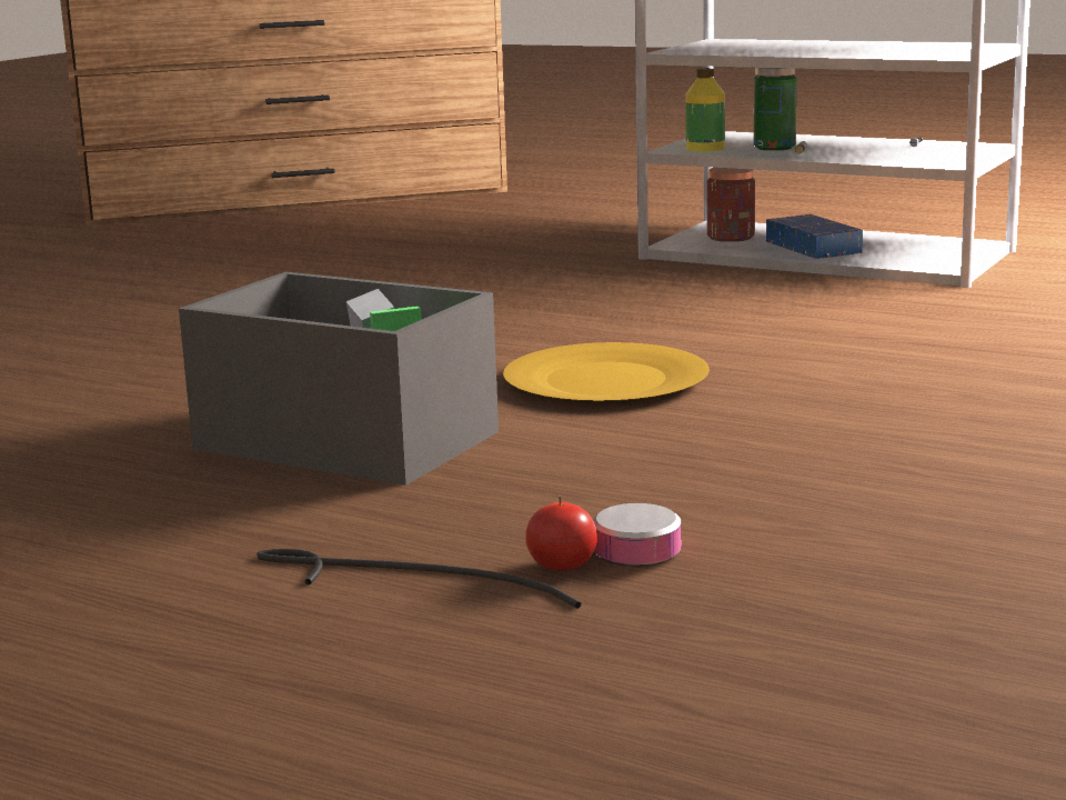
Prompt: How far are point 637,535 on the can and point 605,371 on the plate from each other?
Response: around 0.65 metres

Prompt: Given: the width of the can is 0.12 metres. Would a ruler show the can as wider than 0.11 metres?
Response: yes

